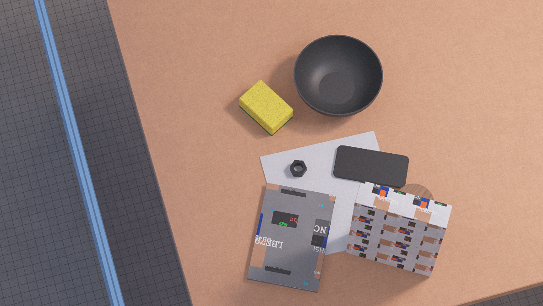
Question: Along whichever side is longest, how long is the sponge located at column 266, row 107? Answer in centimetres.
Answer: About 11 cm.

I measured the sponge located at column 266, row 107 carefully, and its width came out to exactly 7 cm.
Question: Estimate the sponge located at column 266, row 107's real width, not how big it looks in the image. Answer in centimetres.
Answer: 7 cm.

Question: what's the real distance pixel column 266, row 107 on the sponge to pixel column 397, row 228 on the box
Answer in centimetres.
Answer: About 43 cm.

